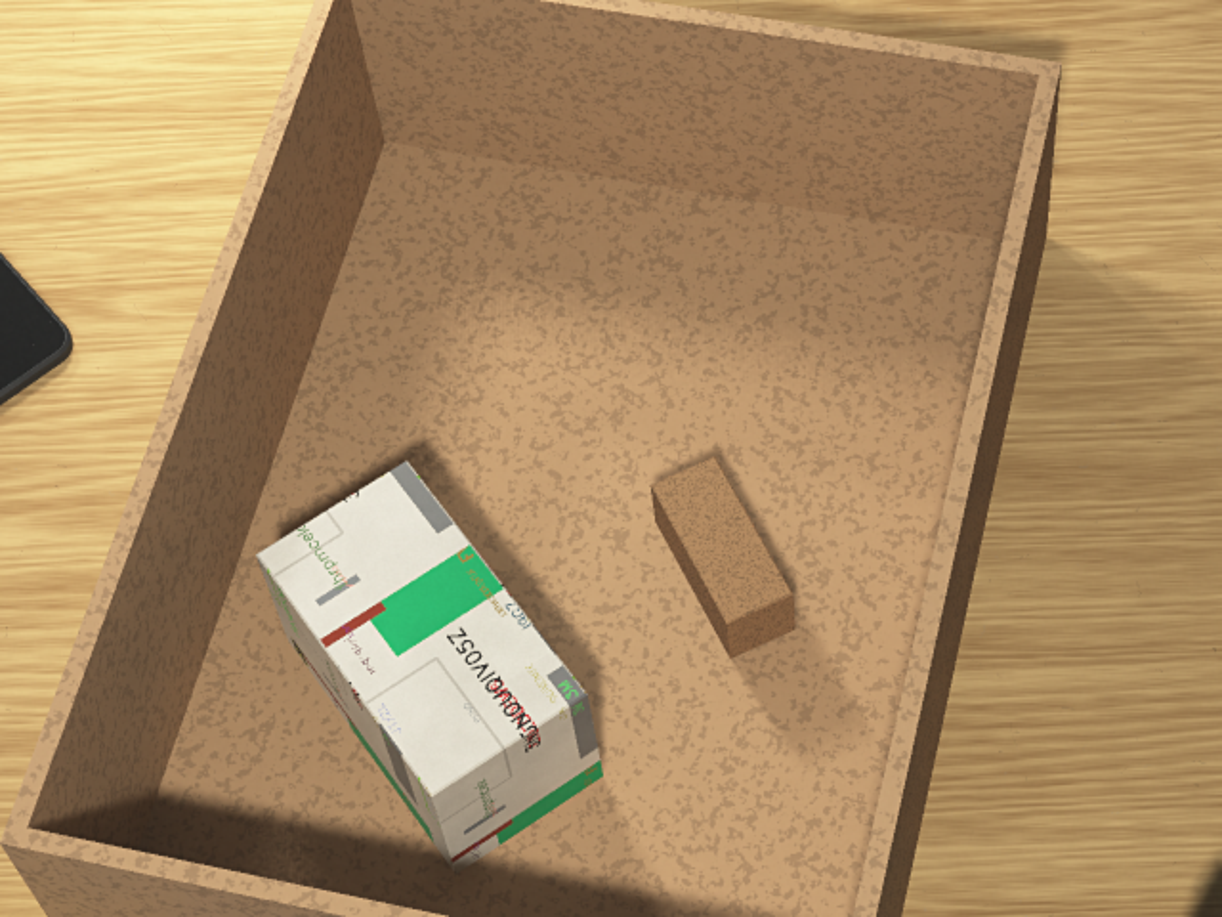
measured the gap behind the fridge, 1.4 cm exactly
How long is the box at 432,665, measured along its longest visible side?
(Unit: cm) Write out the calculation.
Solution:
Depth ≈ 113.2 cm
Opposite edges: (327, 513), (543, 814)
Size in the image = sqrt((543 - 327)^2 + (814 - 513)^2) = 370 px
Focal length ≈ 2970 px
Actual size = depth * size in the image / focal length = 113.2 * 370 / 2970 = 14.1 cm
